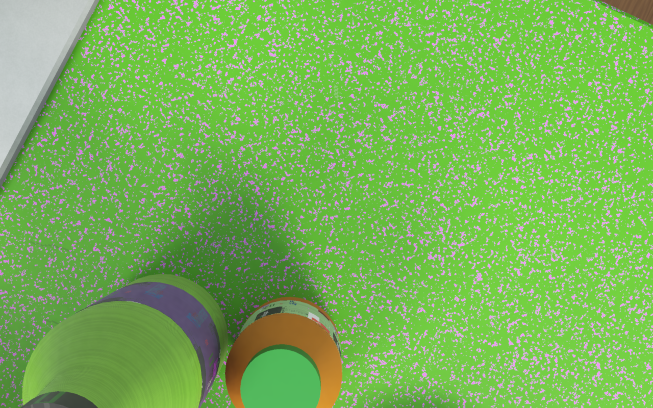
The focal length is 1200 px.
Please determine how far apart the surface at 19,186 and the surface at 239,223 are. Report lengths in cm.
10.2 centimetres
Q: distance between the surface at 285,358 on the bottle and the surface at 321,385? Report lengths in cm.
2.4 centimetres
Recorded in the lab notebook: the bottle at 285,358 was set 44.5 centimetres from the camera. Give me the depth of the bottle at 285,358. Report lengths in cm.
44.5 centimetres
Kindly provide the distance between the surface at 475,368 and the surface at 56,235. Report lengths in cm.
20.1 centimetres
